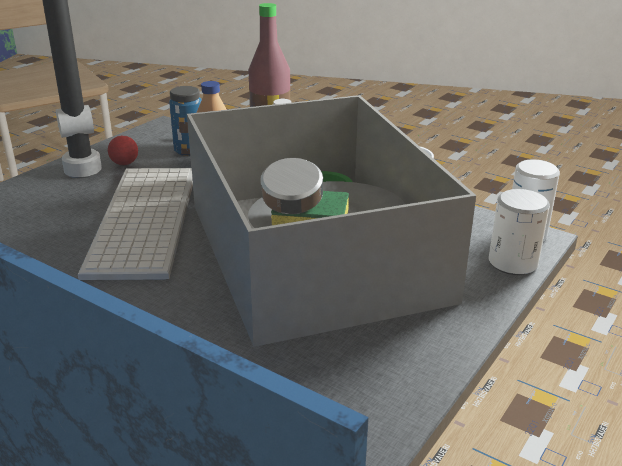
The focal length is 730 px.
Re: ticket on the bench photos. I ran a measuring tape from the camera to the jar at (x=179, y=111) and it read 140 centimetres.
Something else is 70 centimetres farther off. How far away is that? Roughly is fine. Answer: 210 centimetres
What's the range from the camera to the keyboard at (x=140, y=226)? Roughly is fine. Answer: 117 centimetres
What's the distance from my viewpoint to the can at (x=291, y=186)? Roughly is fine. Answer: 98 centimetres
